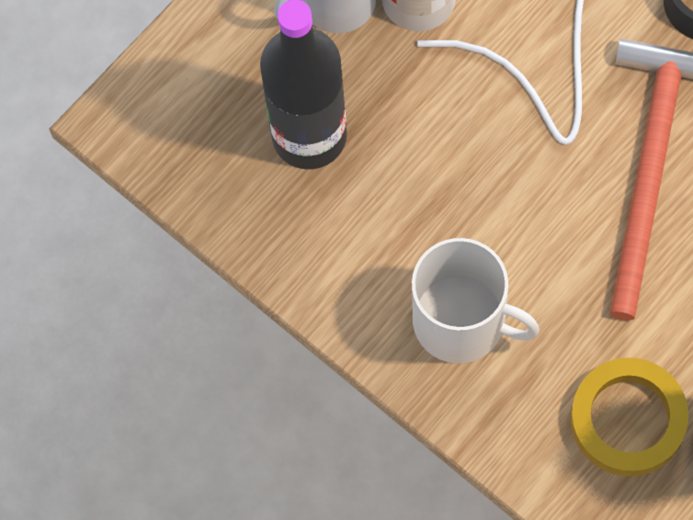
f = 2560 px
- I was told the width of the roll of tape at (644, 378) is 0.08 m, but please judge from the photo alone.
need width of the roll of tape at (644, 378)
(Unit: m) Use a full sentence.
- The physical width of the roll of tape at (644, 378) comes out to 0.11 m.
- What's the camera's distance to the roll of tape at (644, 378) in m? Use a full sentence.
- The roll of tape at (644, 378) is at a depth of 2.46 m.
